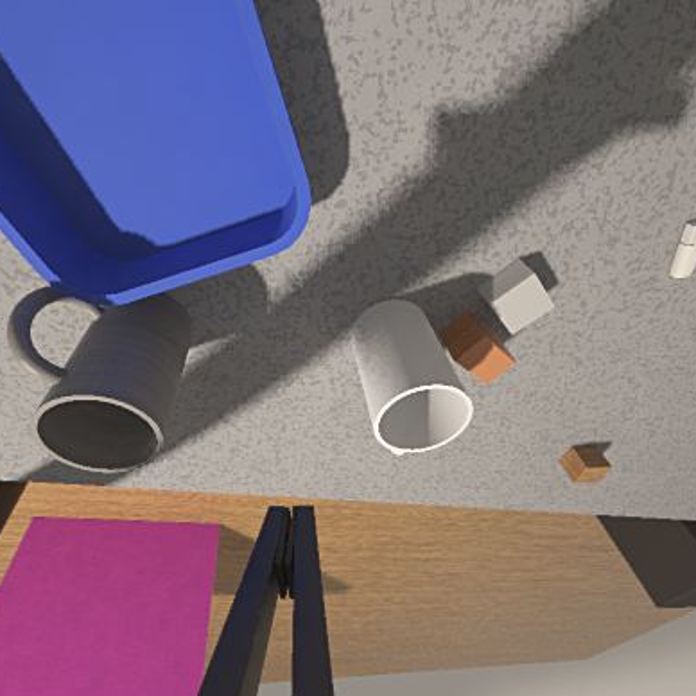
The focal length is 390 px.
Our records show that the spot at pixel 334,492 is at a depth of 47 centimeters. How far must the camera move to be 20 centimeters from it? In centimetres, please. 27 centimeters
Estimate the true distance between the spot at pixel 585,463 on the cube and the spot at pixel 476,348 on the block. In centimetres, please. 27 centimeters
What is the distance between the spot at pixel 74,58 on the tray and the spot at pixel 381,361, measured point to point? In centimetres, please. 23 centimeters
